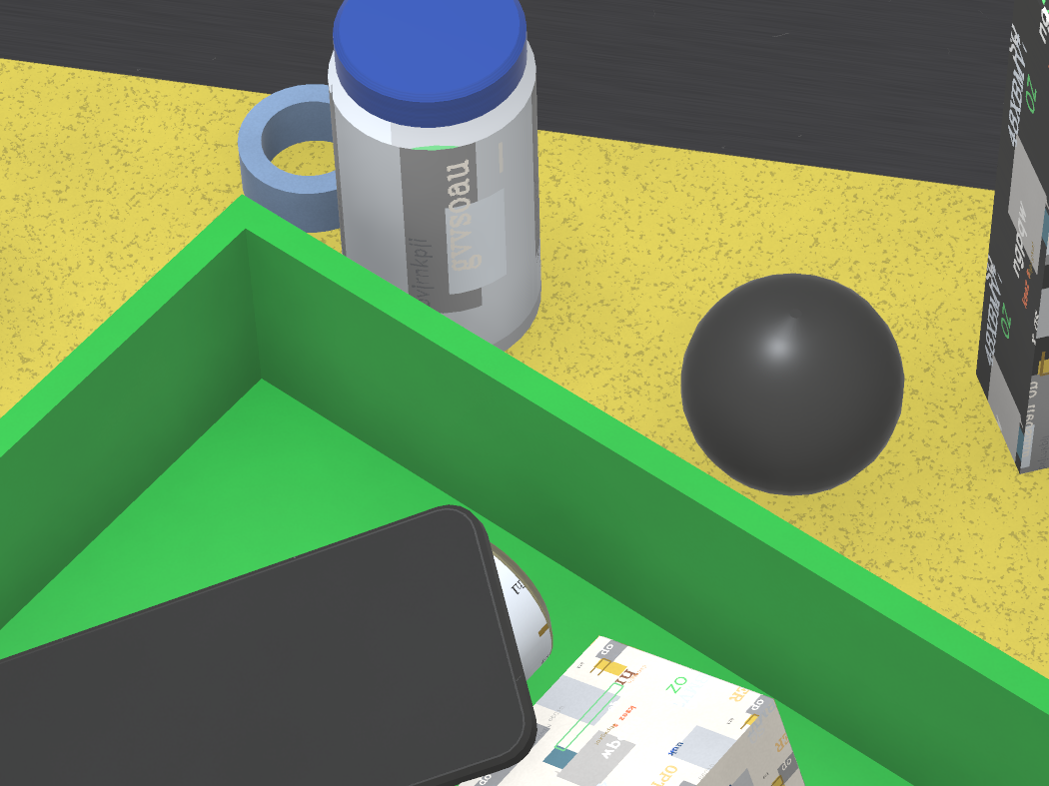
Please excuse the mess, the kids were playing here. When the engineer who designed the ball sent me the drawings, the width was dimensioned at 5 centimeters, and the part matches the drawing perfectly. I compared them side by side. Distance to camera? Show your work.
True span = 5.0 cm (given)
Edge pixels: (681, 373), (903, 395)
Apparent span = √((903 − 681)² + (395 − 373)²) = 223 px
Focal length ≈ 4260 px
Distance from the camera = focal length × true span / apparent span = 4260 × 5.0 / 223 = 95.5 cm
